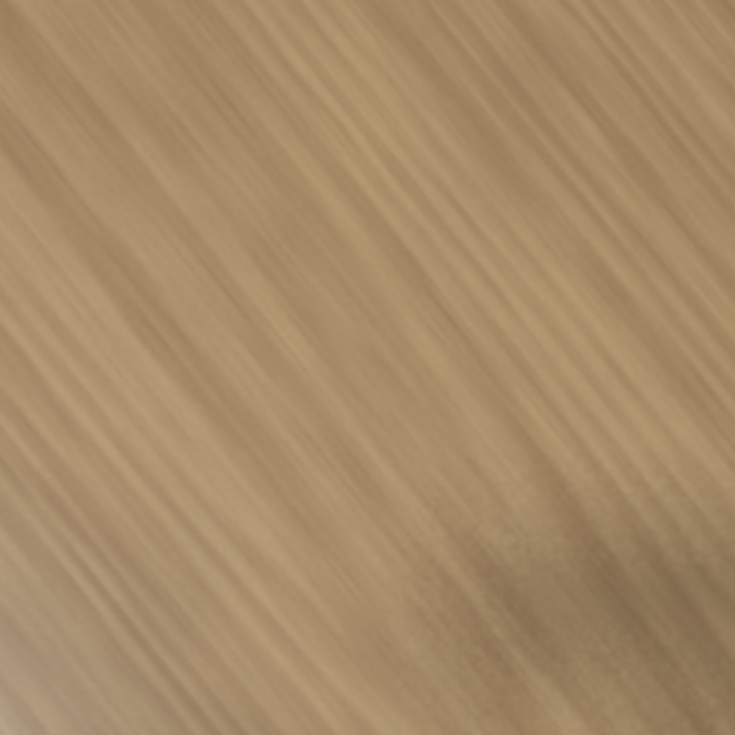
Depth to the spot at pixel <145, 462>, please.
Approximately 9.9 inches
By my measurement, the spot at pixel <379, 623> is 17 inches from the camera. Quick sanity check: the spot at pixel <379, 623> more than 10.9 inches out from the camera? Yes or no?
Yes
